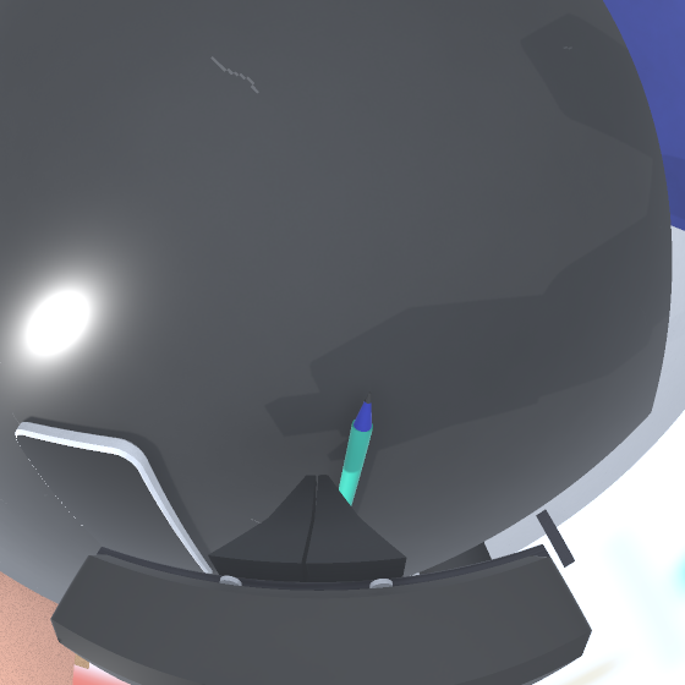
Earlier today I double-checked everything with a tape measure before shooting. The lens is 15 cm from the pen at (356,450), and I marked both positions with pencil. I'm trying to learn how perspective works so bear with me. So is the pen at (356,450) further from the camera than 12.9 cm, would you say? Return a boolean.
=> true
